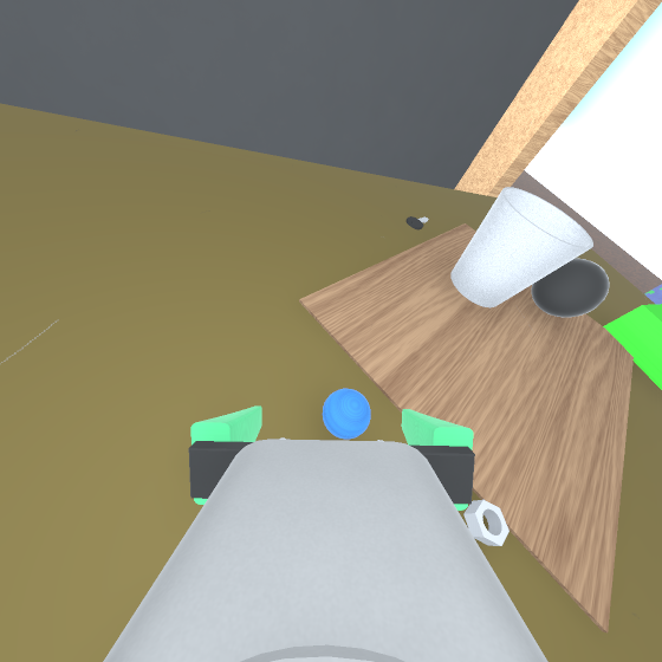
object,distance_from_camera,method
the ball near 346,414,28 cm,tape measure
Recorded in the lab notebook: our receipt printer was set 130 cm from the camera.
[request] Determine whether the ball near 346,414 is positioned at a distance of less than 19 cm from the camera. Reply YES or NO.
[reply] NO
